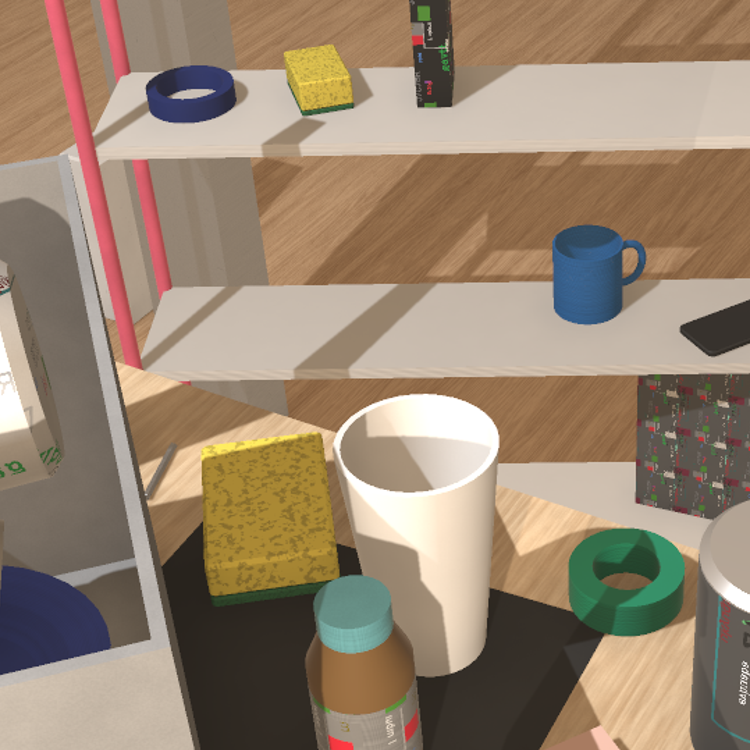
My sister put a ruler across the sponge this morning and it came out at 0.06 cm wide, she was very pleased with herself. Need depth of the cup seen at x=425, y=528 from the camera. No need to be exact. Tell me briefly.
The depth is 0.66 m.
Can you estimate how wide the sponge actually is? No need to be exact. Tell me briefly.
It looks closer to 0.06 m, so I'd double-check that 0.06 cm.
